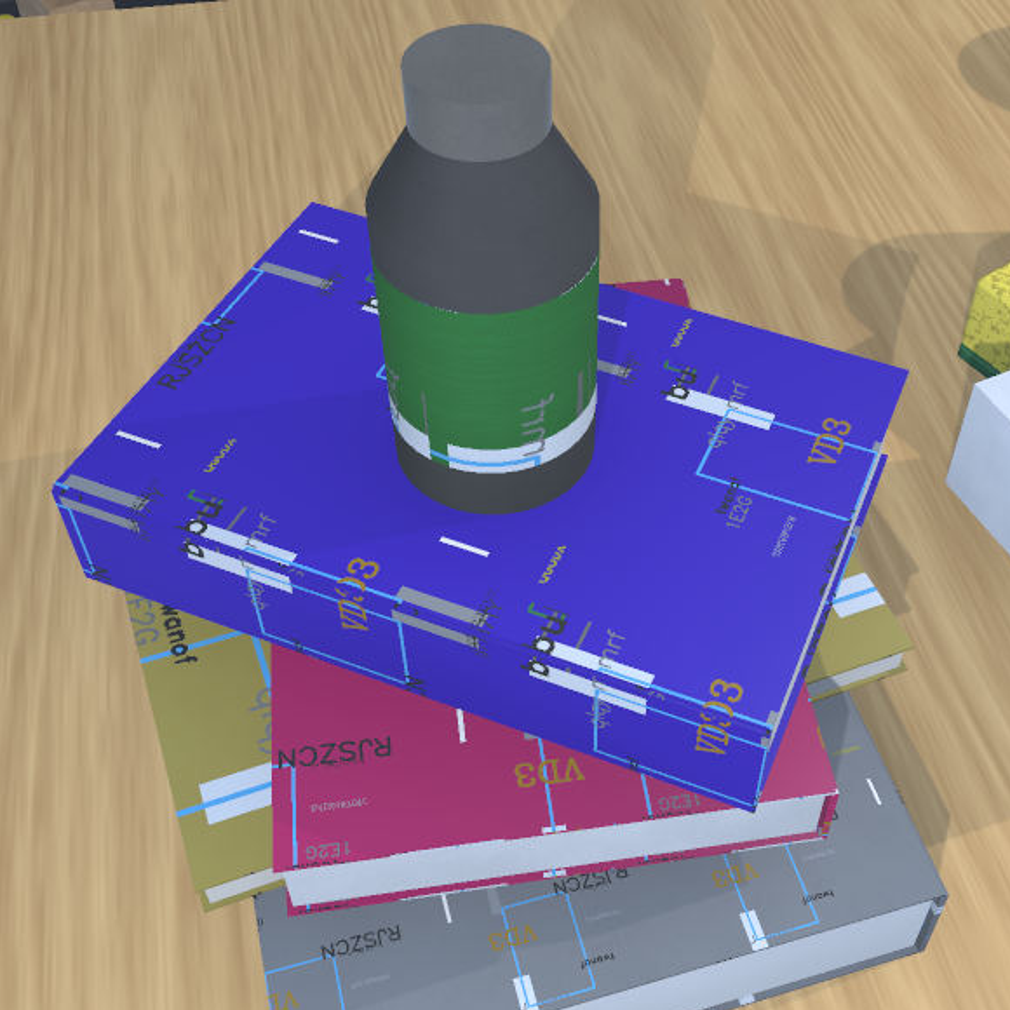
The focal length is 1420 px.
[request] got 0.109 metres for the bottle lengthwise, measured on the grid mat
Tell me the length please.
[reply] 0.109 metres.
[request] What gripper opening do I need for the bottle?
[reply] 0.046 metres
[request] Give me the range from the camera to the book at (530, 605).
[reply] 0.317 metres.
